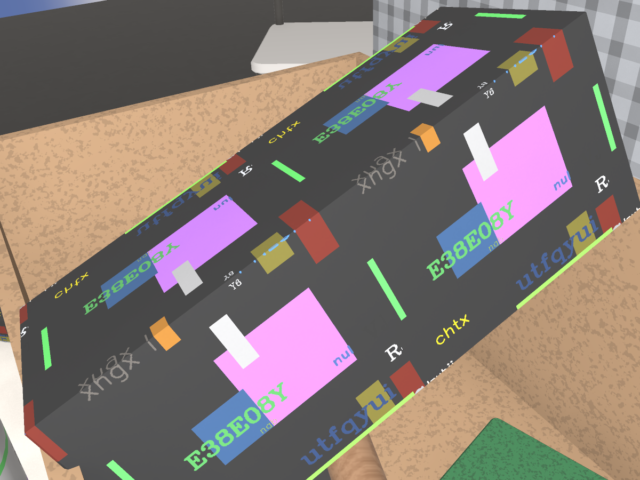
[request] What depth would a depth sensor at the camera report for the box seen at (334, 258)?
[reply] ~0.187m
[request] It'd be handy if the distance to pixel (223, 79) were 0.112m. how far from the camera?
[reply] ~3.057m
